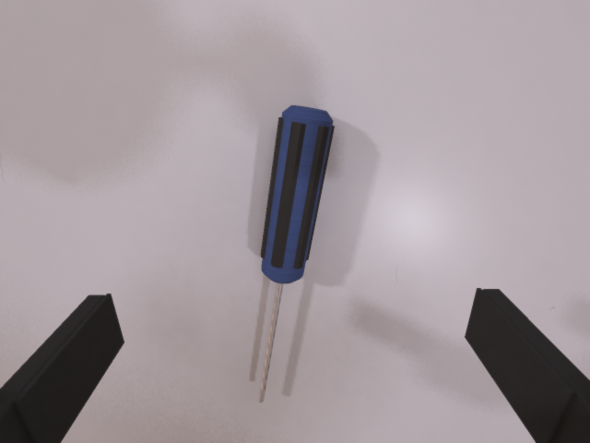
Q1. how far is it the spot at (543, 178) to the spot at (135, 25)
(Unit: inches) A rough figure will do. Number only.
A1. 7

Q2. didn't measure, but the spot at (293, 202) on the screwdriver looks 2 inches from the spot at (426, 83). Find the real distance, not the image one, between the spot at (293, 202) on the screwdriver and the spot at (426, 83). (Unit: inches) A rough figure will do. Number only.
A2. 3

